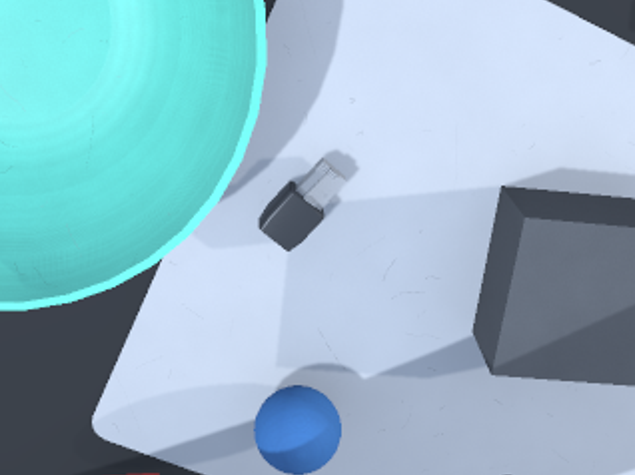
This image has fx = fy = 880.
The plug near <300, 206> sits 12.7 inches from the camera.
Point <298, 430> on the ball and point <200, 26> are 6 inches apart.
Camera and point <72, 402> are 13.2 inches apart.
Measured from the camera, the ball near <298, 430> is 12.2 inches away.
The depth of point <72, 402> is 13.2 inches.
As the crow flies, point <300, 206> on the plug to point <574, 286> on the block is 3.7 inches.
